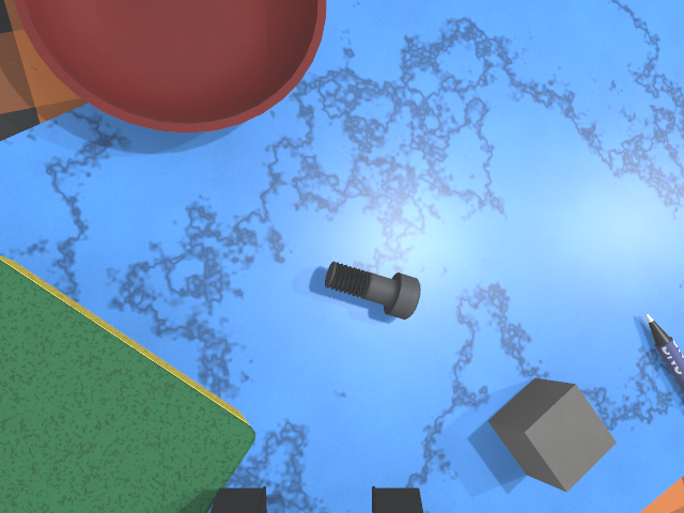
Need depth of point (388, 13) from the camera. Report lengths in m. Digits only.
0.243
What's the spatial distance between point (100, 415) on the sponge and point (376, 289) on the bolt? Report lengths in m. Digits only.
0.096
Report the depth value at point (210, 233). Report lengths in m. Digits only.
0.217
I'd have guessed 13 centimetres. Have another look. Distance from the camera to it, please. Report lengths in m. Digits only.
0.217
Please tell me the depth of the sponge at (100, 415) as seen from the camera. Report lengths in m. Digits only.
0.166
